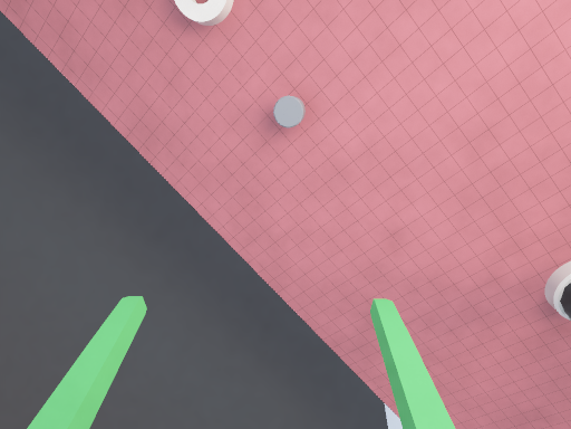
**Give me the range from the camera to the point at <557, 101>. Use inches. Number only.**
12

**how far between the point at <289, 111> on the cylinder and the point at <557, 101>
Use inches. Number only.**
11.2

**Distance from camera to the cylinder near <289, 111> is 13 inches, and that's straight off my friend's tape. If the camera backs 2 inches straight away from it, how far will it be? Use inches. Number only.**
15

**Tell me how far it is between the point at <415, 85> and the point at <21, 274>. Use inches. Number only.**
25.6

